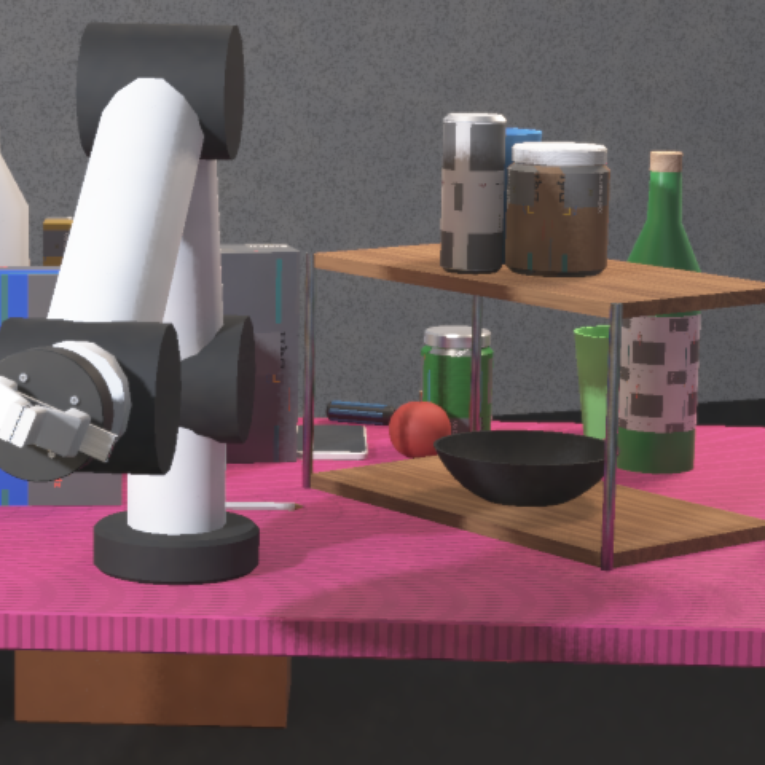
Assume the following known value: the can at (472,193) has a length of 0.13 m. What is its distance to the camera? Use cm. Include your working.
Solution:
Physical size ≈ 13.0 cm (your figure)
Edges: (470, 273), (475, 114)
Apparent size = √((475 - 470)² + (273 - 114)²) = 159 px
Focal length ≈ 2640 px
Distance from the camera = focal length · physical size / apparent size = 2640 · 13.0 / 159 = 215.8 cm
